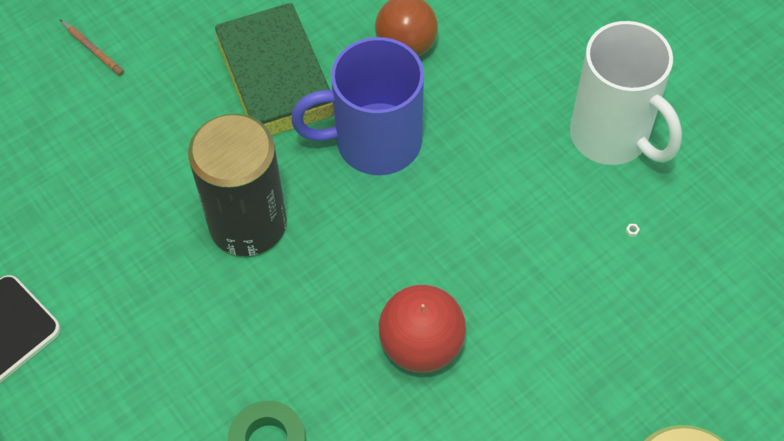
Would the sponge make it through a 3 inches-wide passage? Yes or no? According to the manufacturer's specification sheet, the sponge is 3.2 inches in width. no
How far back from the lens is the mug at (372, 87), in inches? about 45.7 inches
